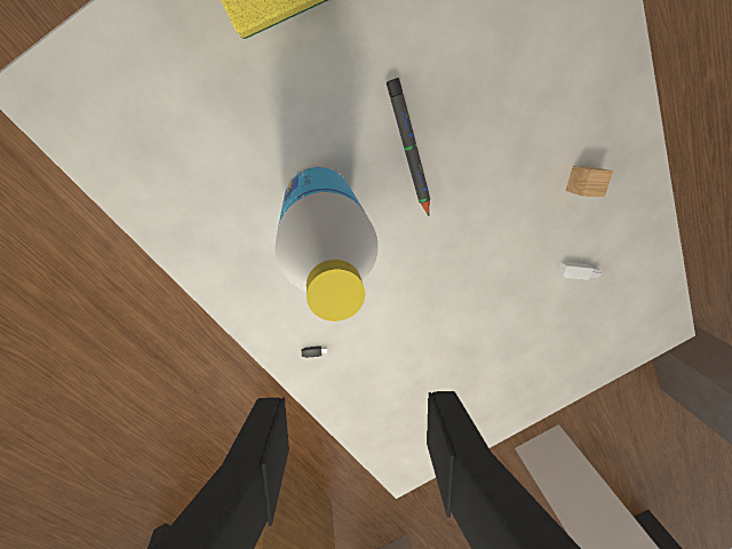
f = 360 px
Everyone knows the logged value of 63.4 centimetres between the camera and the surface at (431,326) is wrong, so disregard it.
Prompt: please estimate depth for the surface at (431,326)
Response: 46.6 centimetres.

